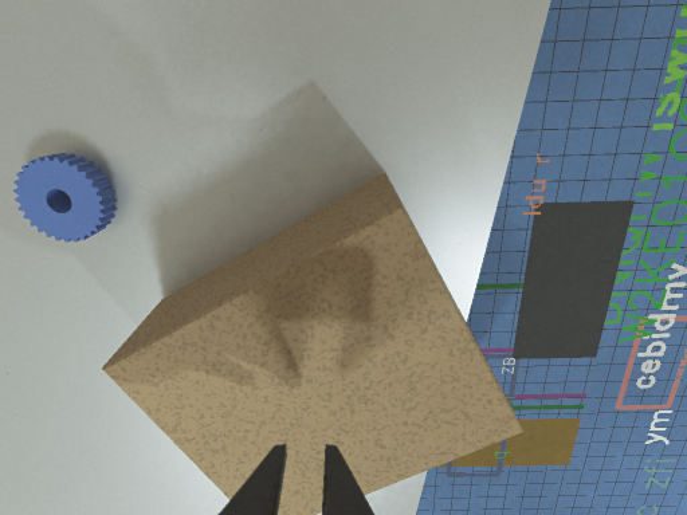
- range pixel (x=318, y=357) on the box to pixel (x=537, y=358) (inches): 5
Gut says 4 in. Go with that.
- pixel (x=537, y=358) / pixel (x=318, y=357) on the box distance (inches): 5
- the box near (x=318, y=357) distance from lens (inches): 5
